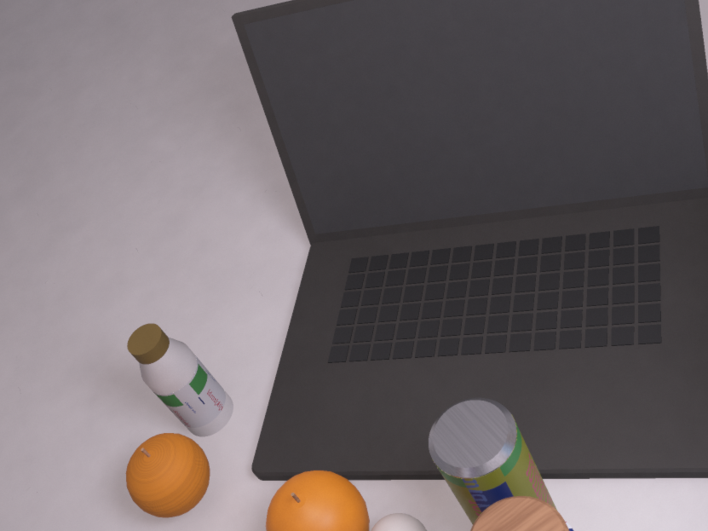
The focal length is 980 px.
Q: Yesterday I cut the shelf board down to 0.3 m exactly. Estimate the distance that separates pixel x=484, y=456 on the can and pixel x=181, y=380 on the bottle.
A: approximately 0.299 m
